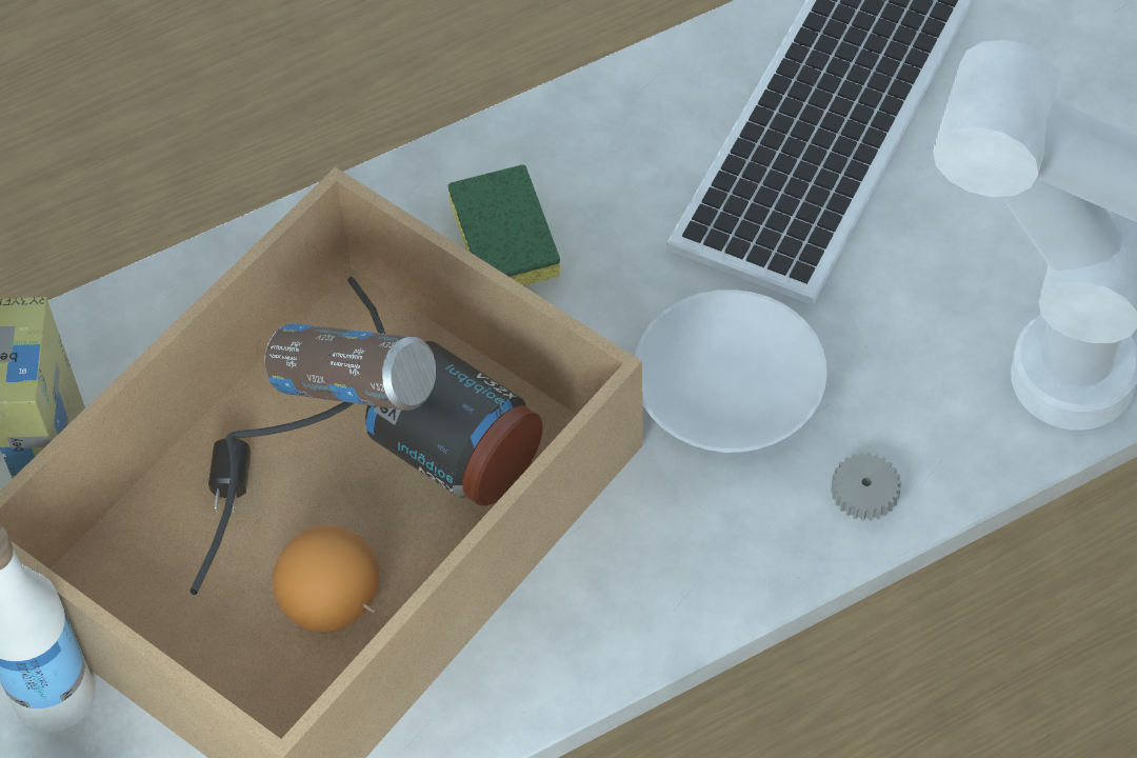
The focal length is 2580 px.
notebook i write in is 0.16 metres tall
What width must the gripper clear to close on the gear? I'd say 0.05 metres.
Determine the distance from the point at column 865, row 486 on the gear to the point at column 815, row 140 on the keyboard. Close to 0.33 metres.
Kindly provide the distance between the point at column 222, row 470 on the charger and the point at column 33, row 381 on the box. 0.18 metres or so.
